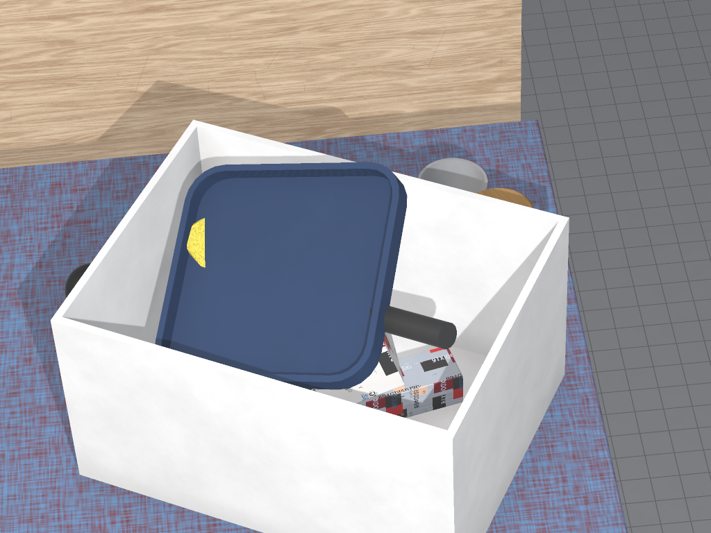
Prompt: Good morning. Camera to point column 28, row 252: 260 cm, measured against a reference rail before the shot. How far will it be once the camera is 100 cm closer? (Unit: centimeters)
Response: 160

